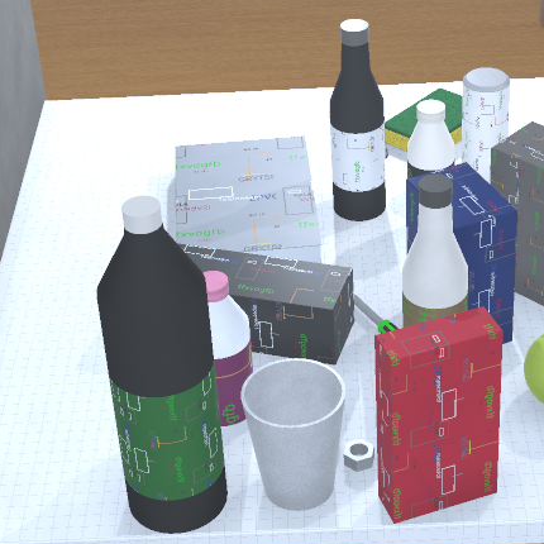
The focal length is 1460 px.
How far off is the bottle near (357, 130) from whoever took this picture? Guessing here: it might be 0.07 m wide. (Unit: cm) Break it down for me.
Actual size ≈ 5.8 cm
Opposite edges: (331, 120), (384, 119)
Size in the image = √((384 - 331)² + (120 - 119)²) = 53 px
Depth = focal length · actual size / size in the image = 1460 · 5.8 / 53 = 159.8 cm
